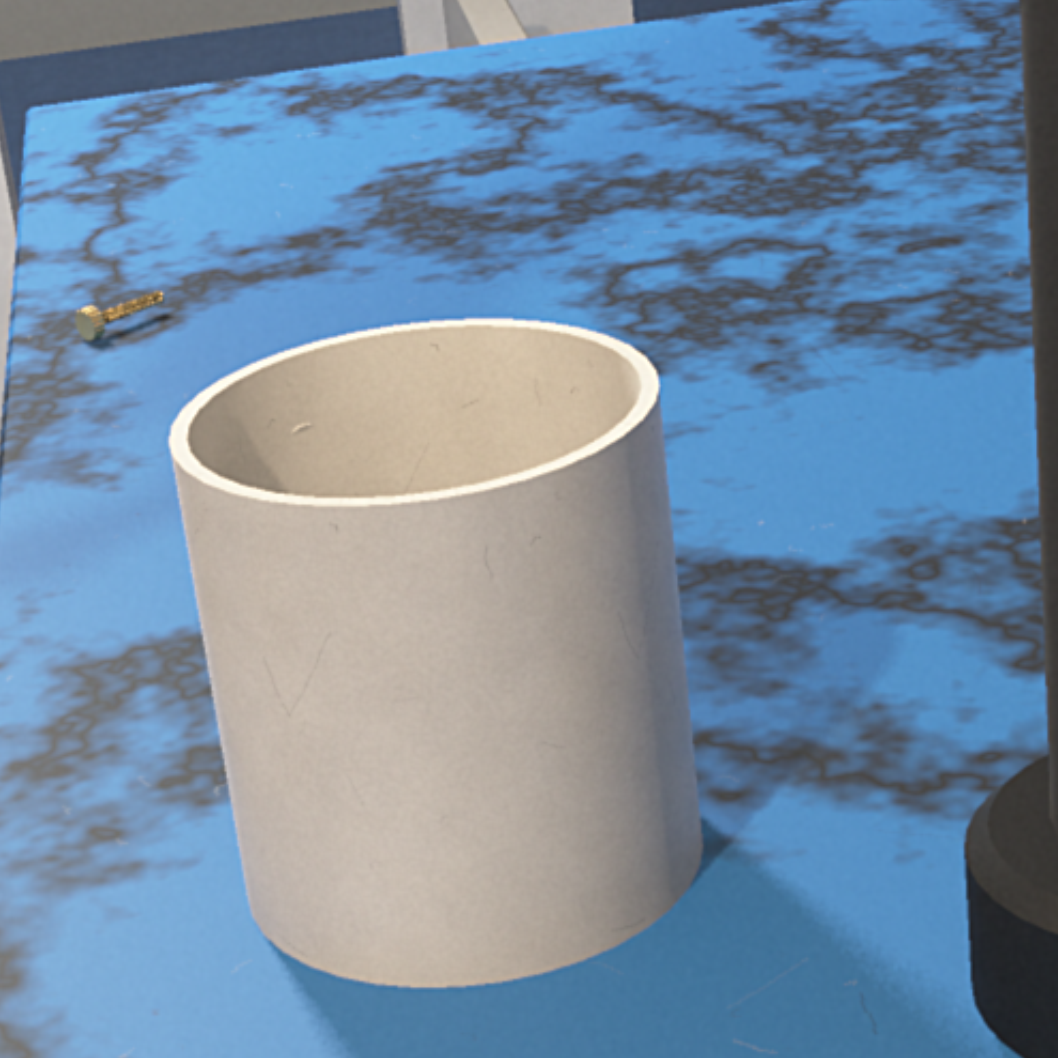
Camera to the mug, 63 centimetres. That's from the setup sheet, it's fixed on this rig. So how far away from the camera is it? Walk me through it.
Distance from the camera = 63.0 cm (from the question)
So the depth is 63.0 cm.
